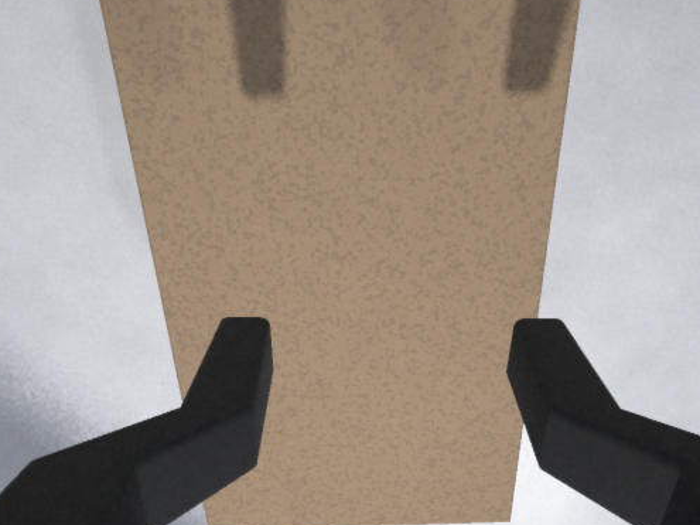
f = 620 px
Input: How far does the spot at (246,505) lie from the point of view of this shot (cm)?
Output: 18.1 cm.
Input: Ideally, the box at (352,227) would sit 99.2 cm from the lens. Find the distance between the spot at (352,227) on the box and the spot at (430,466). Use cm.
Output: 7.8 cm.
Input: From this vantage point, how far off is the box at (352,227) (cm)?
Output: 13.9 cm.
